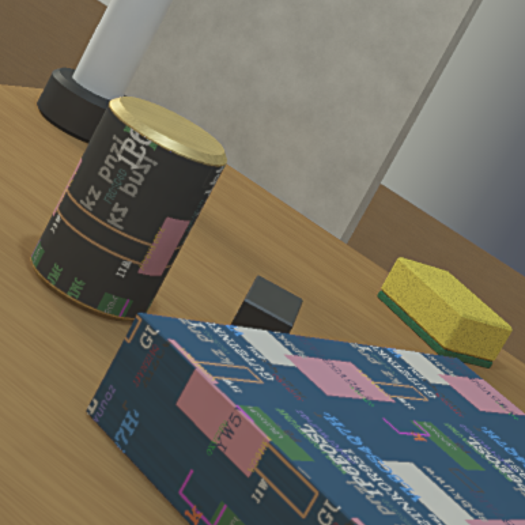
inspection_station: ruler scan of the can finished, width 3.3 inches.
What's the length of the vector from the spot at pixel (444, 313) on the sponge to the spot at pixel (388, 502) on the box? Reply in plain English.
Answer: I get 21.7 inches.
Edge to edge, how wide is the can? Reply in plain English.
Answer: 3.3 inches wide.
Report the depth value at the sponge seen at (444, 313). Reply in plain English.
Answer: 54.2 inches from the camera.
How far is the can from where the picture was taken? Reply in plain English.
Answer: The depth is 40.9 inches.
